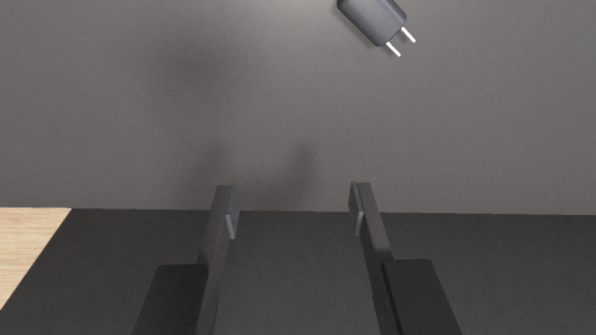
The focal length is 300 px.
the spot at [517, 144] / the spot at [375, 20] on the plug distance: 20.4 cm
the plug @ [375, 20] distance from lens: 18.7 cm
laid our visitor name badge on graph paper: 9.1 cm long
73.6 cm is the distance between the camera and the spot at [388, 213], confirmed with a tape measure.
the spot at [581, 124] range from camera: 27.3 cm
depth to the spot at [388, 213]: 73.6 cm
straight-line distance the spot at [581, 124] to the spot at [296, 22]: 27.6 cm
